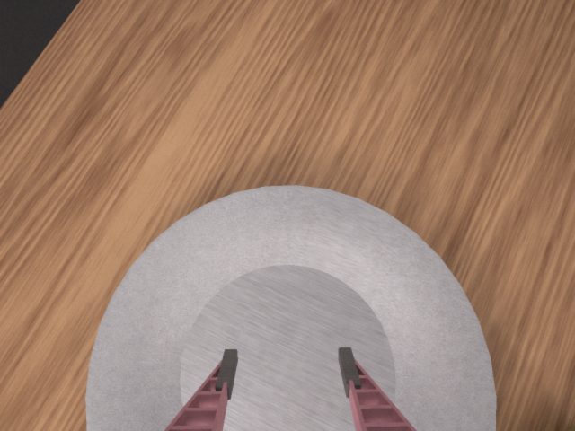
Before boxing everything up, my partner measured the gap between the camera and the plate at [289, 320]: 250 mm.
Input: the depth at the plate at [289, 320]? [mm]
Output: 250 mm
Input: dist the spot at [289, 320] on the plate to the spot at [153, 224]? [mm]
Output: 126 mm
